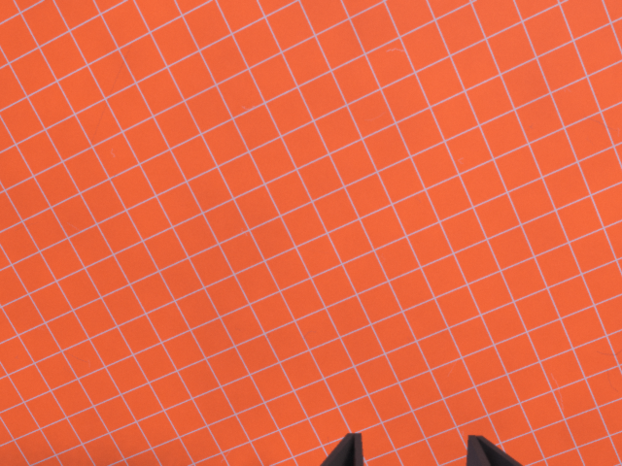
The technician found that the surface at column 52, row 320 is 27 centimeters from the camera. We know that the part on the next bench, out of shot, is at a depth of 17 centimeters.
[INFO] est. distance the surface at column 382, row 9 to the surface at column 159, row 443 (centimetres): 20.2
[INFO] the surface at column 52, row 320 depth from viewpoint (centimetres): 27
